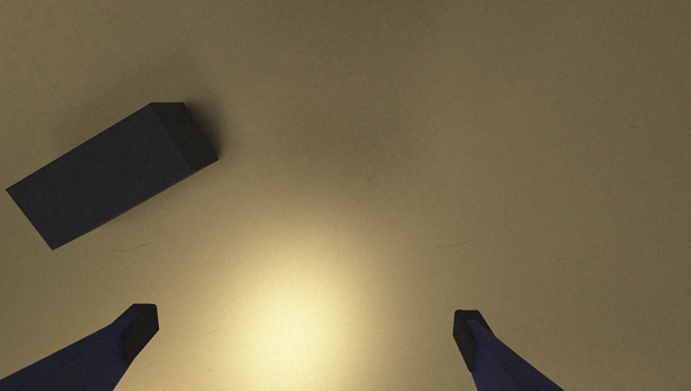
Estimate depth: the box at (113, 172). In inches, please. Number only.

6.5

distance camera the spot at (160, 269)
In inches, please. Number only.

8.4

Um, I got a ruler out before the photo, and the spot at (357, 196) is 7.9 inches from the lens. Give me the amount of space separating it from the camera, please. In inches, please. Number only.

7.9

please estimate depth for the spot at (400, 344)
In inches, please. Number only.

8.7

